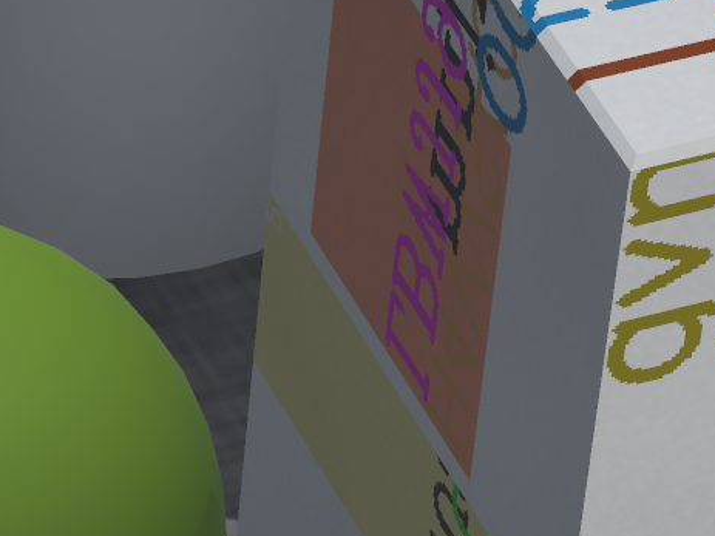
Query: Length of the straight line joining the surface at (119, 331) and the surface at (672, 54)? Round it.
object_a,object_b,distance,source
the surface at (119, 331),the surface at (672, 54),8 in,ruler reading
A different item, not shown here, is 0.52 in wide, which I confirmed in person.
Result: 8 in
